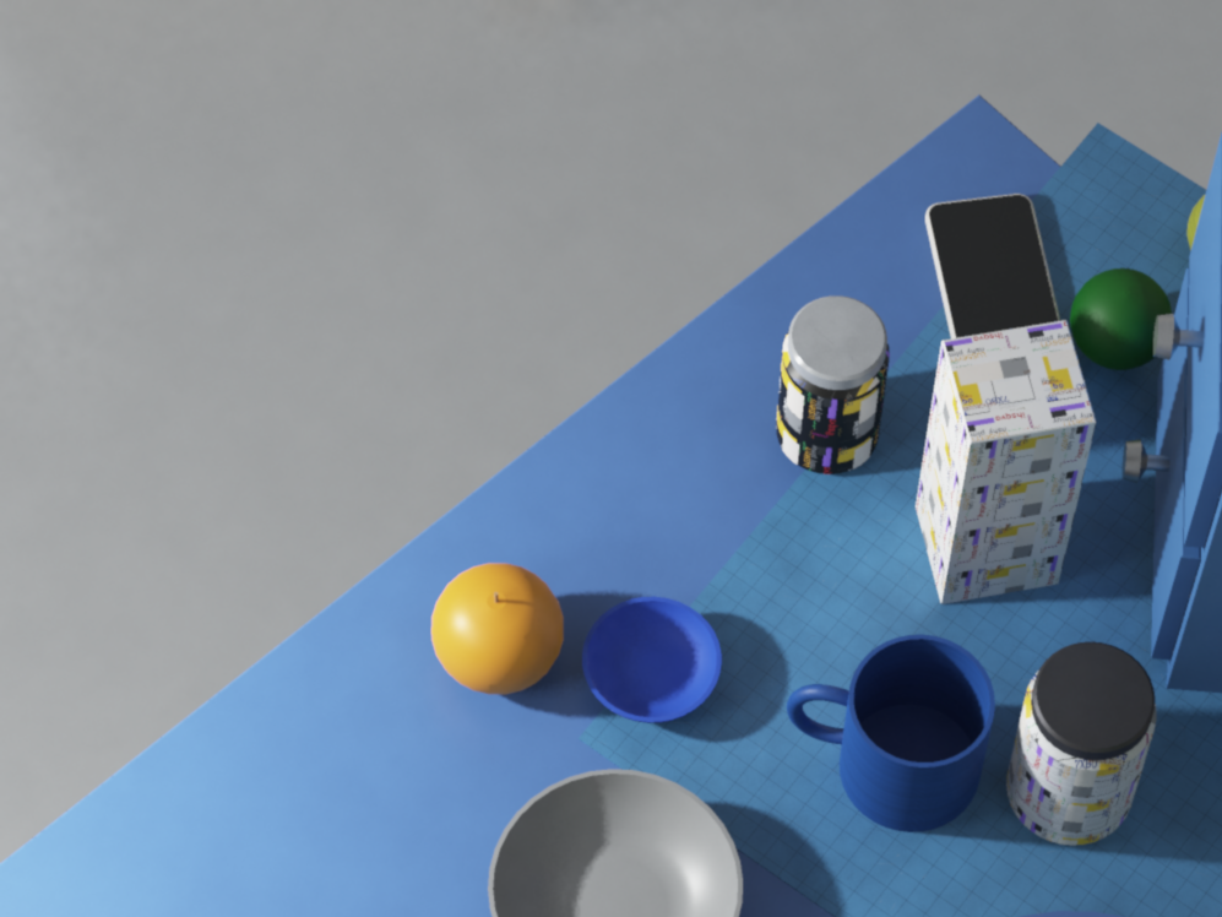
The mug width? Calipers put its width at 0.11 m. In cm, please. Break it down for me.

Actual size = 11.0 cm, as given
No estimate is needed, so the answer is 11.0 cm.
